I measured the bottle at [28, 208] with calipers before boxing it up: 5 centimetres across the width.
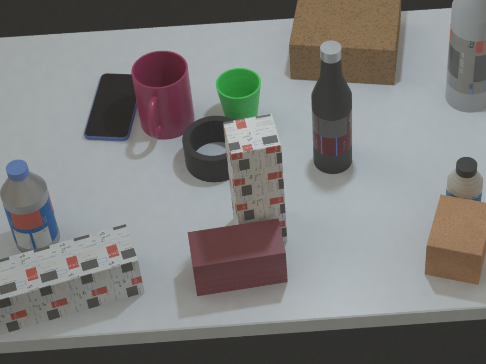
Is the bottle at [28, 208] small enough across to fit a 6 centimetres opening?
yes
